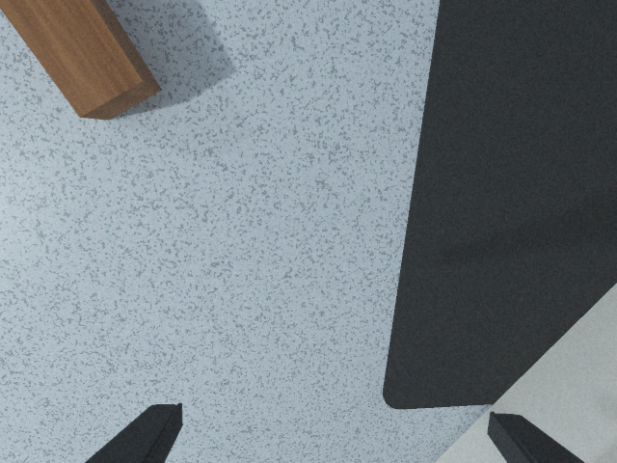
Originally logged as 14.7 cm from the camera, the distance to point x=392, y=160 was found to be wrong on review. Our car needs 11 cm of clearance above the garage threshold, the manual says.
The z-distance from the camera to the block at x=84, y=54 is 10.9 cm.
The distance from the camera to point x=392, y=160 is 15.6 cm.
